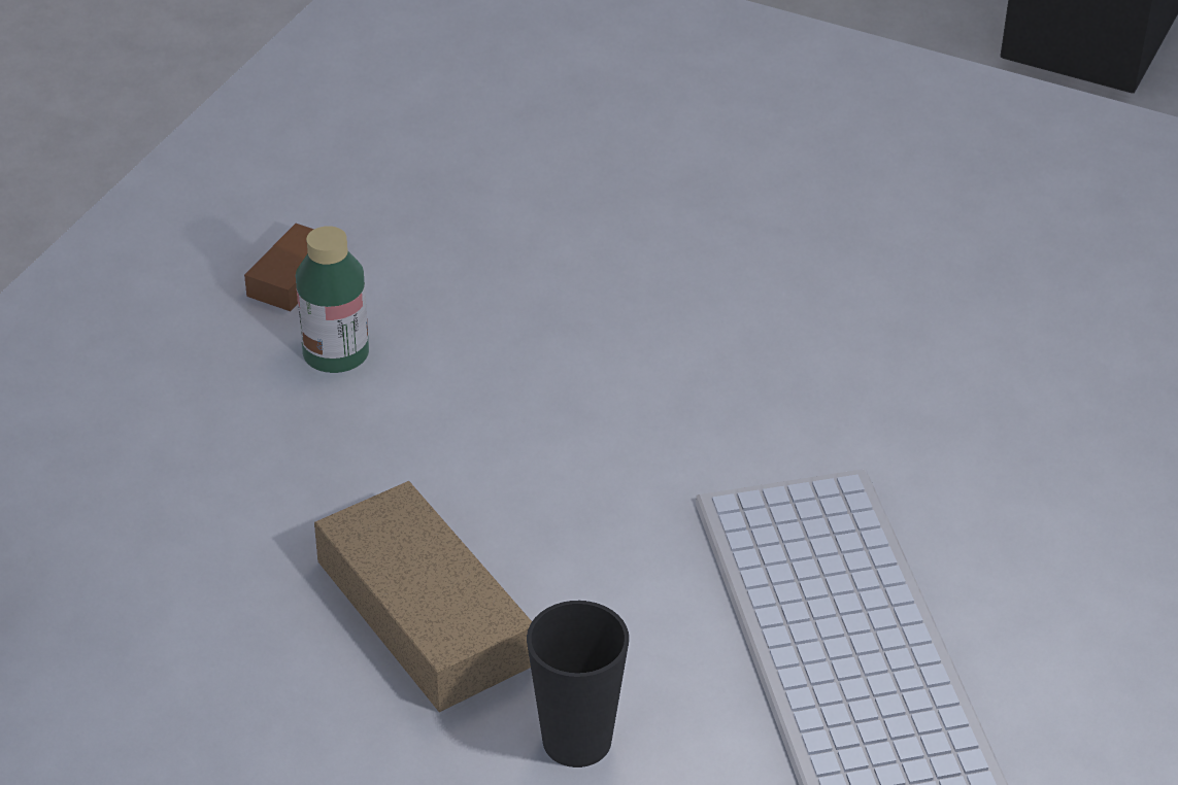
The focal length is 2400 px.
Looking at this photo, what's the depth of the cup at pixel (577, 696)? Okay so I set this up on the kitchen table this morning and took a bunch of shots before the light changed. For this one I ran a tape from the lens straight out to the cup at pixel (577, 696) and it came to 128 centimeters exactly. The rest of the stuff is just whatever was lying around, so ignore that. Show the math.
Distance ≈ 128.0 cm (from the question)
Answer: 128.0 cm
